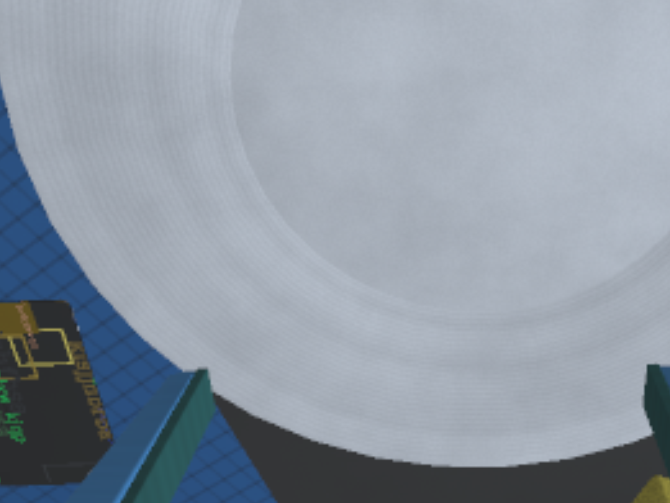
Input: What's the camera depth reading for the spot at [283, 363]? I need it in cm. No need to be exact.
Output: 22cm
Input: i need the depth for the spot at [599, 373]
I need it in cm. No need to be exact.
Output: 21cm
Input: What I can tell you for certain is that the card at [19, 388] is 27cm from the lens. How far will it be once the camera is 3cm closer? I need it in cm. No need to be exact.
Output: 24cm
